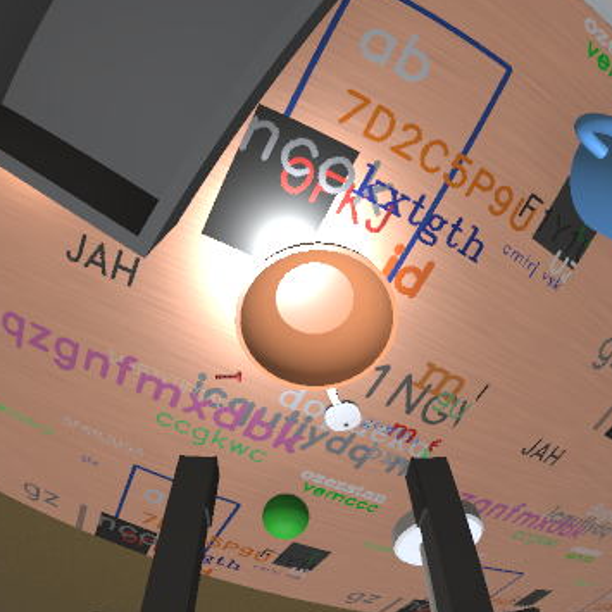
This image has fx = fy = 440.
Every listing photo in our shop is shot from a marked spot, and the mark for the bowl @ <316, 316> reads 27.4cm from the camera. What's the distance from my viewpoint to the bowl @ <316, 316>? 27.4cm
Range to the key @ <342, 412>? roughly 30.9cm
